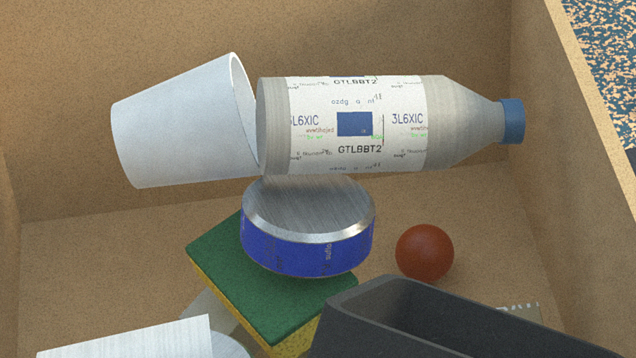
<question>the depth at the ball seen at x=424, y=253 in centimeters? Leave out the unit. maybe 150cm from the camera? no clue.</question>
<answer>108.1</answer>
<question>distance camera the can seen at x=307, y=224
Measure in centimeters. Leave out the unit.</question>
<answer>94.3</answer>
